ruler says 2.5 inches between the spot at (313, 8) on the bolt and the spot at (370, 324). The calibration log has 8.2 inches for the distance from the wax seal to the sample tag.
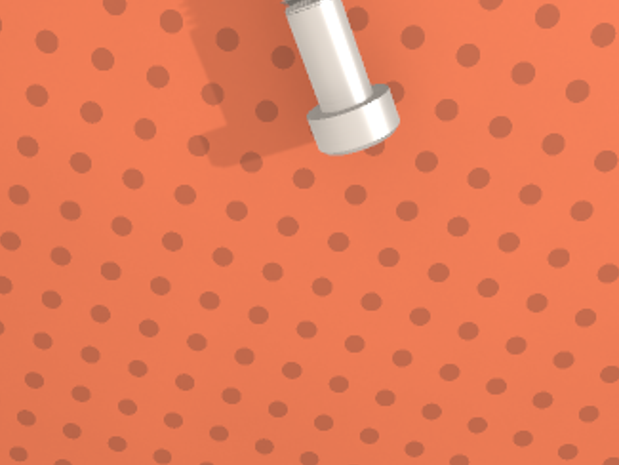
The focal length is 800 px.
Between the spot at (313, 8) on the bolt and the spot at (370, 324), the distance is 2.5 inches.
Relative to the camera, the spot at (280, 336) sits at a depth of 6.2 inches.
